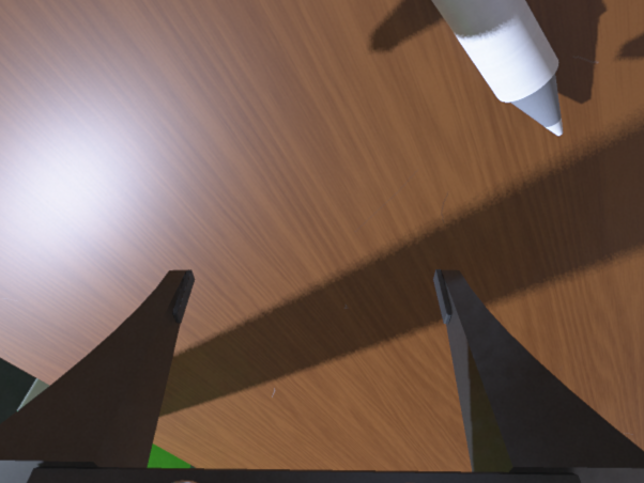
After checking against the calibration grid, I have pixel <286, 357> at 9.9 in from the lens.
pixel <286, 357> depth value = 9.9 in
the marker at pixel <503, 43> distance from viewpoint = 4.3 in
